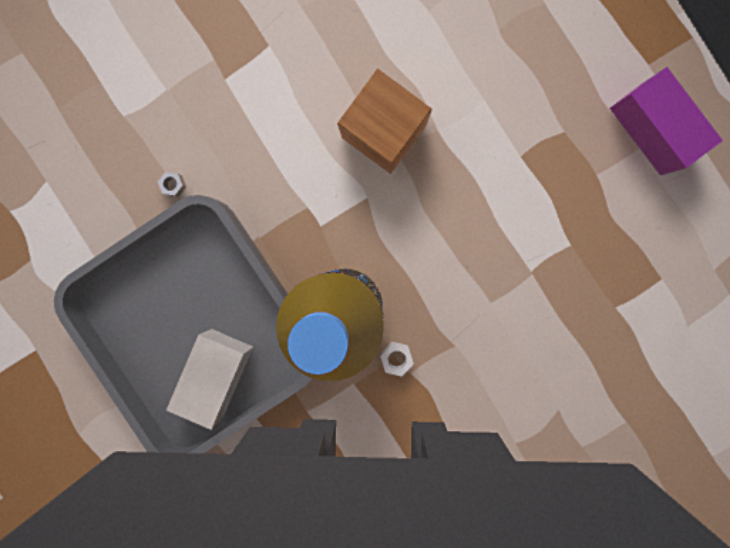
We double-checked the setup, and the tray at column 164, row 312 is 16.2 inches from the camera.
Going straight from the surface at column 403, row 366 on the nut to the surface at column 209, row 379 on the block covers 5.6 inches.
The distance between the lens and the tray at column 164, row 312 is 16.2 inches.
